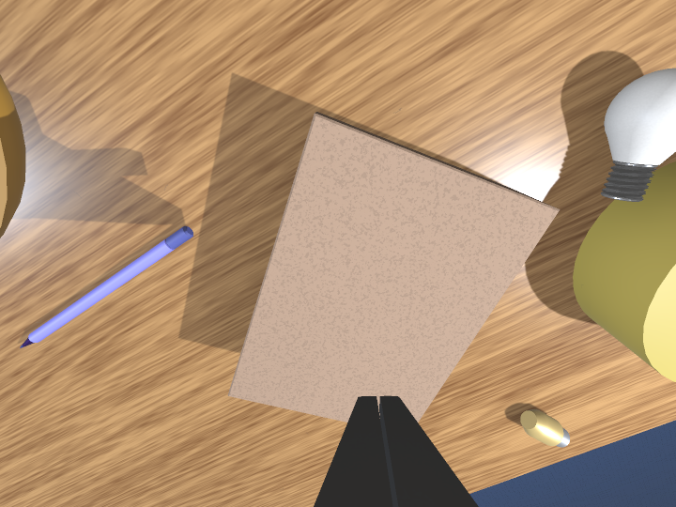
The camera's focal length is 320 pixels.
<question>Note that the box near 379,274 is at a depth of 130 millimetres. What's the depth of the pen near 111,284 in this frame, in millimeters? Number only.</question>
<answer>162</answer>
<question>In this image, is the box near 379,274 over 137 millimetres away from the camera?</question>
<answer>No.</answer>
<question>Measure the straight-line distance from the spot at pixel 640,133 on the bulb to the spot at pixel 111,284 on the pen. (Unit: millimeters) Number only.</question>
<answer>243</answer>
